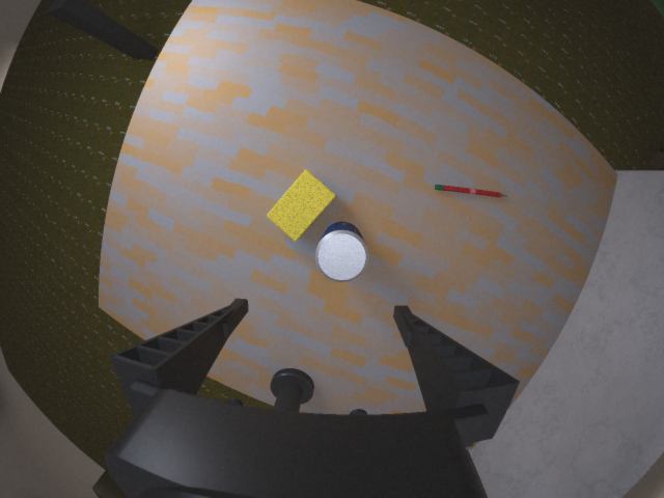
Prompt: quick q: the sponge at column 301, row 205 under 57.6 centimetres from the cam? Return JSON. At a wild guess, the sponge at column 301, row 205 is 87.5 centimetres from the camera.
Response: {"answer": true}

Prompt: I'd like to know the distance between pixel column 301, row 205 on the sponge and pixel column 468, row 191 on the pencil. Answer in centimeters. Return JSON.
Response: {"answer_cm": 28.1}

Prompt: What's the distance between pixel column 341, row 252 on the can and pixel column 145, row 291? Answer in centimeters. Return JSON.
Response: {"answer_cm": 45.6}

